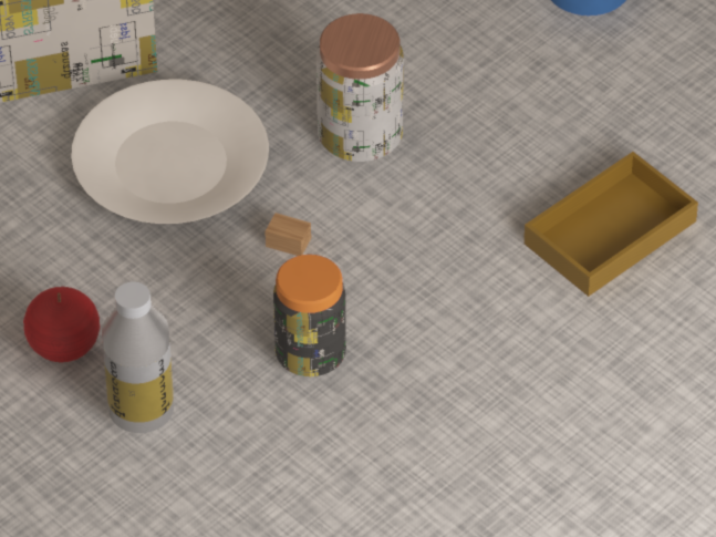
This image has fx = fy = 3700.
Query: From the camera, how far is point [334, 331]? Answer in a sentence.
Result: The depth of point [334, 331] is 3.2 m.
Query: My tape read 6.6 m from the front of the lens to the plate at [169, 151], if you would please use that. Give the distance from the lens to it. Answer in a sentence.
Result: The plate at [169, 151] sits 6.6 m from the camera.
